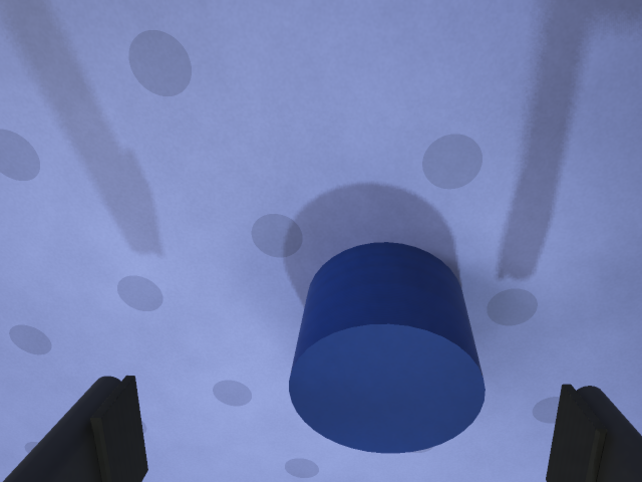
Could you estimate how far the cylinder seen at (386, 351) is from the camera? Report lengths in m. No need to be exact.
0.1 m
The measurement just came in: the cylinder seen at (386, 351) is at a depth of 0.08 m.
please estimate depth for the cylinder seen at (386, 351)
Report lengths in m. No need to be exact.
0.08 m
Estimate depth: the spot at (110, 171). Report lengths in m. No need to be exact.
0.1 m
